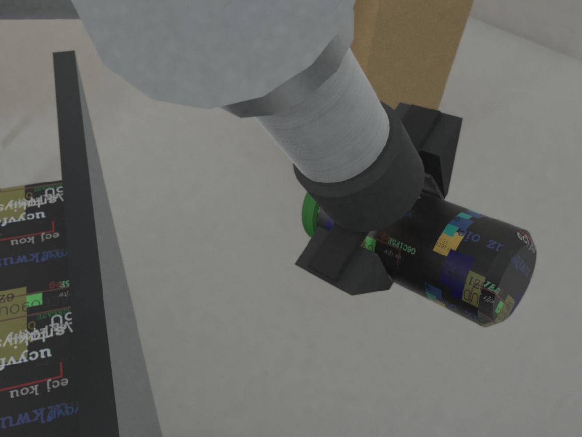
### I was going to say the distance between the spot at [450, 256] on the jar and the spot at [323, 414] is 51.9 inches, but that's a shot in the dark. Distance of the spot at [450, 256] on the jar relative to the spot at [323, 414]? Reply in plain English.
The segment joining the spot at [450, 256] on the jar and the spot at [323, 414] has a length of 41.8 inches.

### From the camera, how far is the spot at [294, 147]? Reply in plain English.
The distance from the camera to the spot at [294, 147] is 10.6 inches.

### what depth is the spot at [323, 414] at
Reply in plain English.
The spot at [323, 414] sits 51.8 inches from the camera.

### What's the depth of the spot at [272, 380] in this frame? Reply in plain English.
The camera is separated from the spot at [272, 380] by 53.6 inches.

